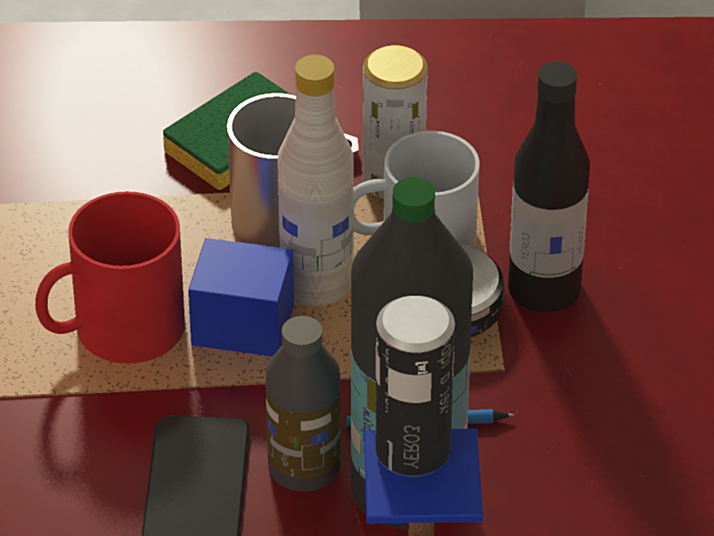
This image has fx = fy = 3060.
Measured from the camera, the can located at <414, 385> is 208 cm away.
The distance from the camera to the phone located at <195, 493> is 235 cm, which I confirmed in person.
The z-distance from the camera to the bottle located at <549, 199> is 241 cm.
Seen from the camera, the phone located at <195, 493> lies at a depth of 235 cm.
